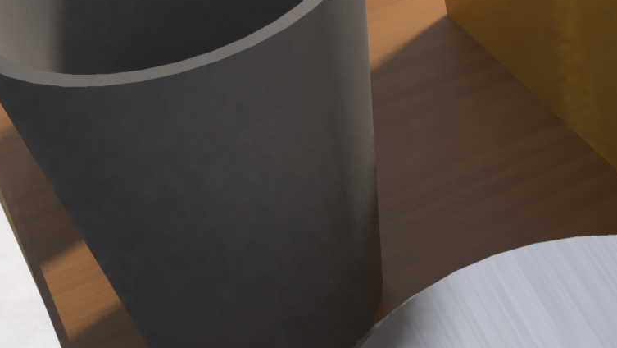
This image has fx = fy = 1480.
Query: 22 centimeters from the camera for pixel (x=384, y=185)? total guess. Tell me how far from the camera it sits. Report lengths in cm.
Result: 30.9
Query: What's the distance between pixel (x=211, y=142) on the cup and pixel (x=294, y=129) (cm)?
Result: 1.4
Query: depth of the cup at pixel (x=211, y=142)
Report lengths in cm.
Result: 22.7
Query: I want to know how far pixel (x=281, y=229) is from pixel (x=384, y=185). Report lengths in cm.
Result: 6.9
